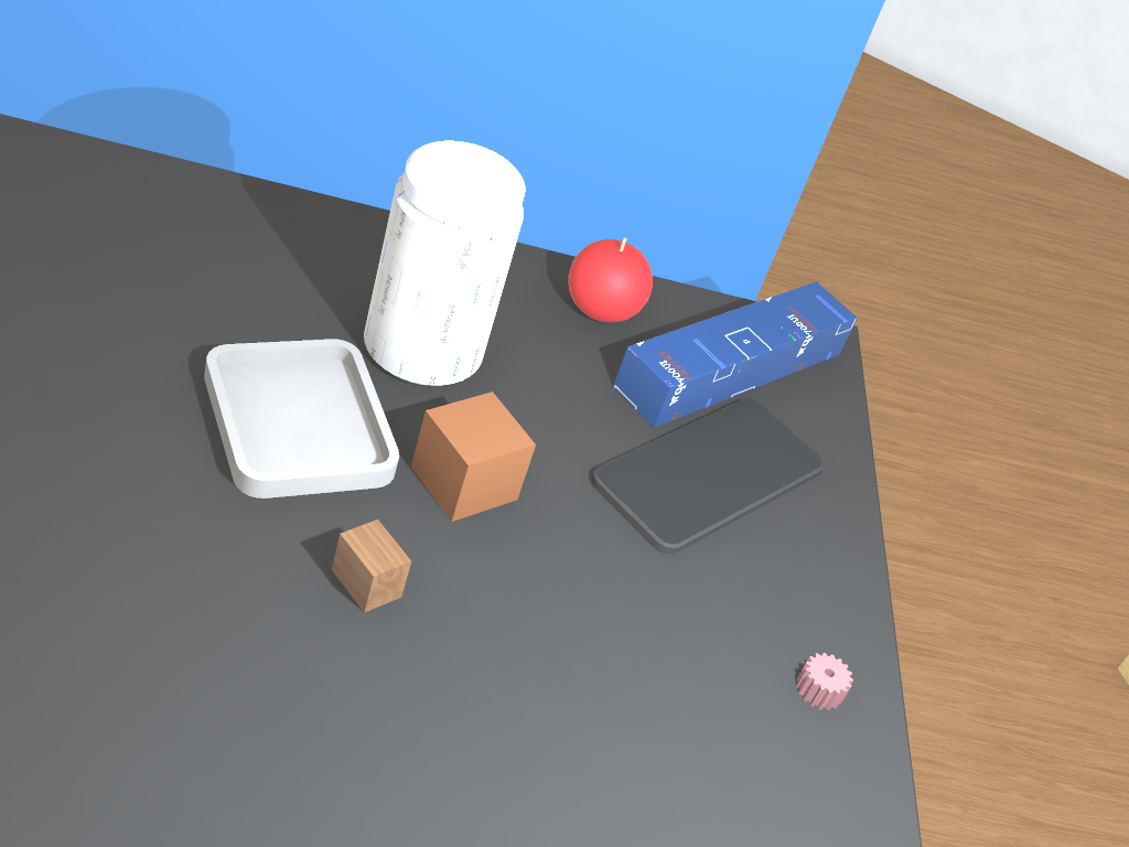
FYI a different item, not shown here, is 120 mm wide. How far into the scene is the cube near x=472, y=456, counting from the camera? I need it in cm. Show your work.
Real span ≈ 7.5 cm
Opposite edges: (416, 473), (529, 436)
Apparent span = √((529 − 416)² + (473 − 436)²) = 119 px
Focal length ≈ 1540 px
Depth = focal length × real span ÷ apparent span = 1540 × 7.5 ÷ 119 = 97.1 cm
